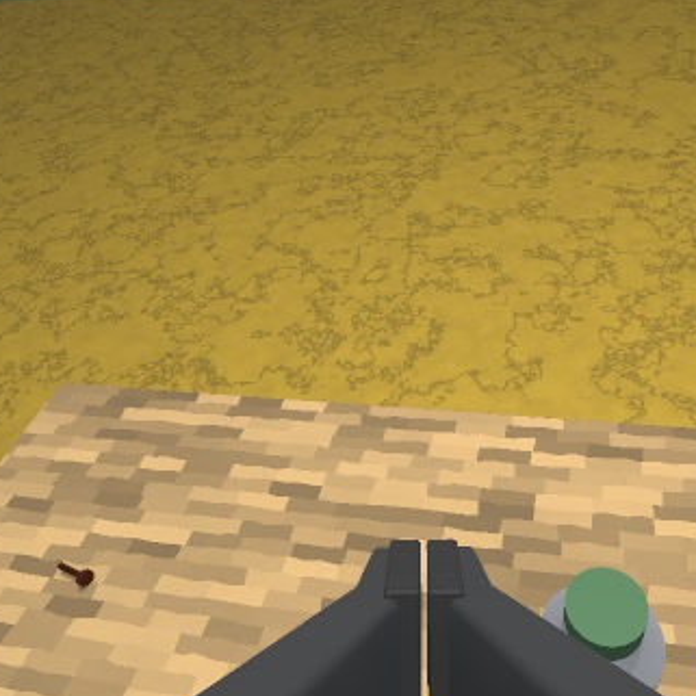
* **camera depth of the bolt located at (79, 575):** 15.7 inches.
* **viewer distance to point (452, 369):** 61.4 inches.
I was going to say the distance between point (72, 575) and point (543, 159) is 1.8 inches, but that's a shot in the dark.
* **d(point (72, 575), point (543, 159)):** 83.8 inches.
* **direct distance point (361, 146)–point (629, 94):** 42.5 inches.
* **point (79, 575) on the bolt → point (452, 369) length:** 48.5 inches.
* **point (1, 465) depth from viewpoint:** 19.4 inches.
